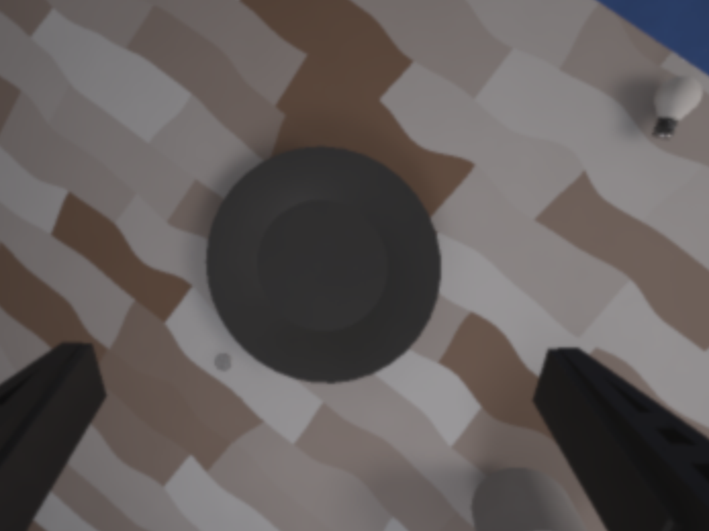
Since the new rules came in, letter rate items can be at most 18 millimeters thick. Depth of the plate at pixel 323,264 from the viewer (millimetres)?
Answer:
The depth is 414 millimeters.
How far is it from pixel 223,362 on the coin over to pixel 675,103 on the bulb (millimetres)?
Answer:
My estimate is 438 millimeters.
